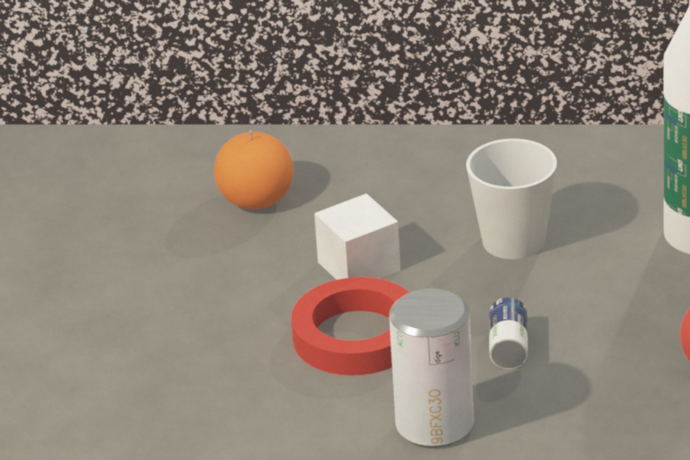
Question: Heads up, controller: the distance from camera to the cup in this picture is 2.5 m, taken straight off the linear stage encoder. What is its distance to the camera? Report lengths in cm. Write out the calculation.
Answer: Distance from the camera = 250.0 cm, as given
So the depth is 250.0 cm.
